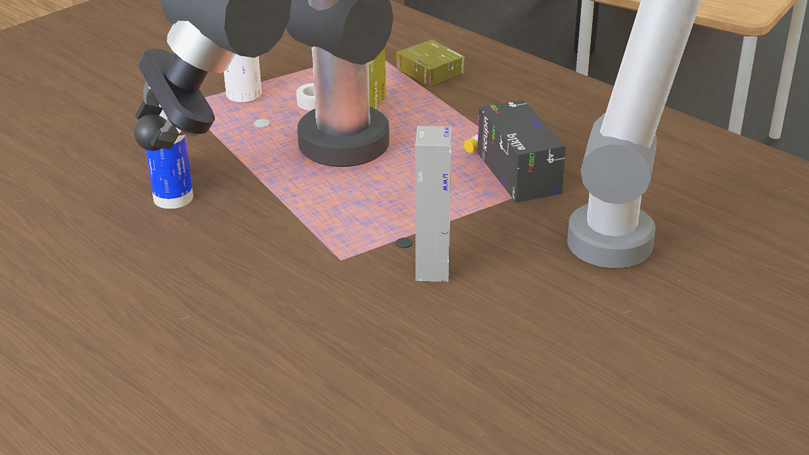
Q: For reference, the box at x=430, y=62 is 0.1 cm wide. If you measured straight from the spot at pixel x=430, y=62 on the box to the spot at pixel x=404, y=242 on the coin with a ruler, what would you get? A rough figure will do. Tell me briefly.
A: Just about 0.4 metres.
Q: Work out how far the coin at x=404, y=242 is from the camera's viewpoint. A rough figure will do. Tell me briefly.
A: Around 1.4 metres.
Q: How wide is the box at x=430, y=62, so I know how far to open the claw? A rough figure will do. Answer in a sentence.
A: About 0.1 metres, going by the photo. Is 0.1 cm a typo?
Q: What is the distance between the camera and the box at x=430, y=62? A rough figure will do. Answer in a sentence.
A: The camera is 1.8 metres from the box at x=430, y=62.
